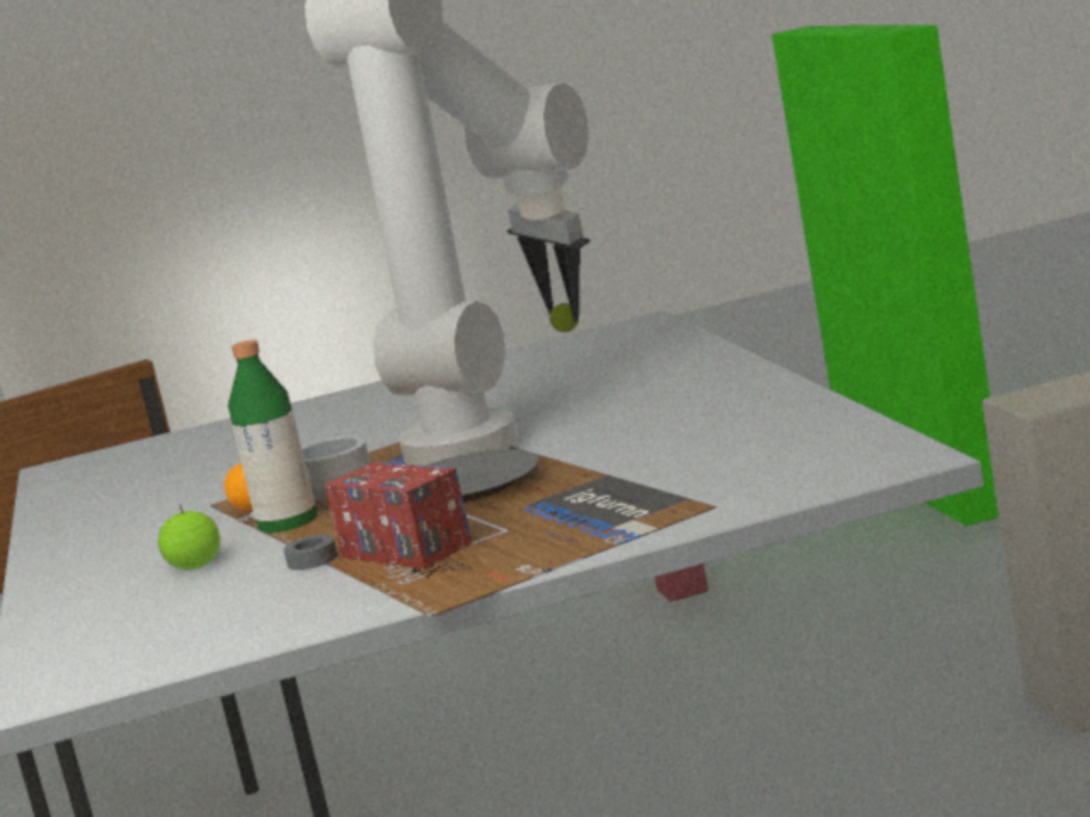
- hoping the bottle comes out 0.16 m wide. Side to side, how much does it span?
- Around 0.07 m across.
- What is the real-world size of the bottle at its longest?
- close to 0.22 m
